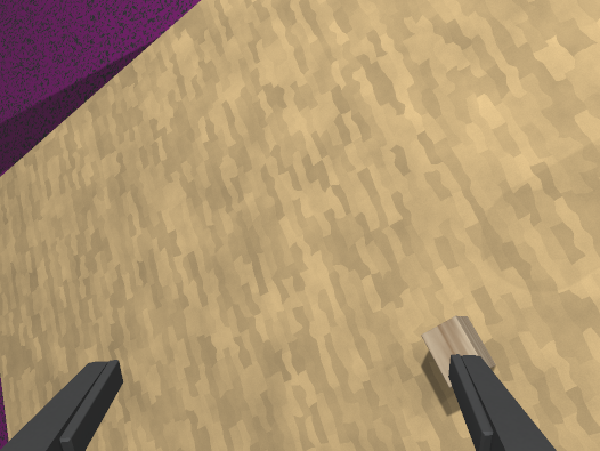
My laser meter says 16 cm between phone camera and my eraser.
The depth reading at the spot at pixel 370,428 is 41 cm.
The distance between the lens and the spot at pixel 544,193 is 37 cm.
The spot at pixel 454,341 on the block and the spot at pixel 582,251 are 11 cm apart.
